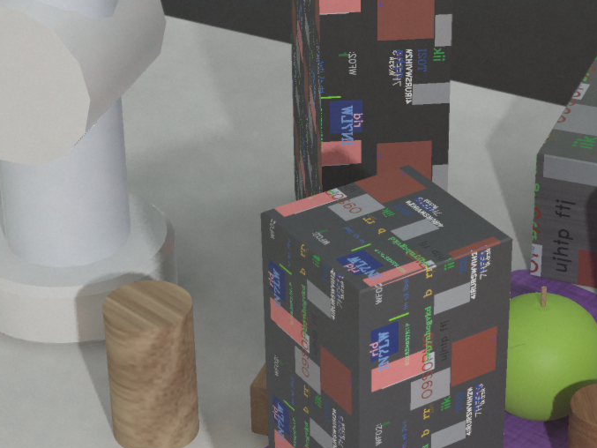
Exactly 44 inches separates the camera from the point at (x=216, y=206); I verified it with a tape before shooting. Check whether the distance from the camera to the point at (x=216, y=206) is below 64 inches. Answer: Yep.
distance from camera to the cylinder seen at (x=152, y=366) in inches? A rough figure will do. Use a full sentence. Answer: The z-distance from the camera to the cylinder seen at (x=152, y=366) is 35 inches.
